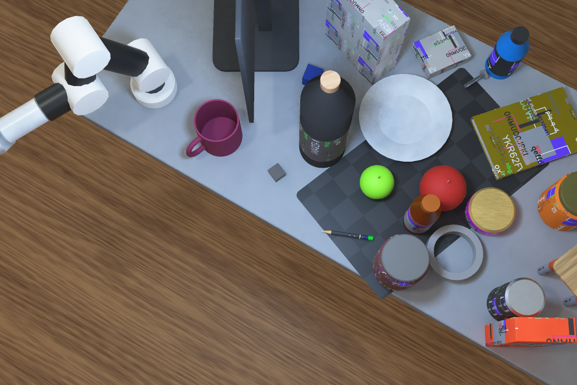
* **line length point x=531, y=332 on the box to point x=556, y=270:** 0.141 metres
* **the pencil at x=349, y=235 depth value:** 1.301 metres
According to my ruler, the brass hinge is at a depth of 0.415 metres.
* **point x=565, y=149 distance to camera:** 1.329 metres
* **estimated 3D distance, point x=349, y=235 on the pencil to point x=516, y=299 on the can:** 0.312 metres
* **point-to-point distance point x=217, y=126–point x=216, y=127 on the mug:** 0.003 metres
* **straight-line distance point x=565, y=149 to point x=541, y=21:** 1.241 metres
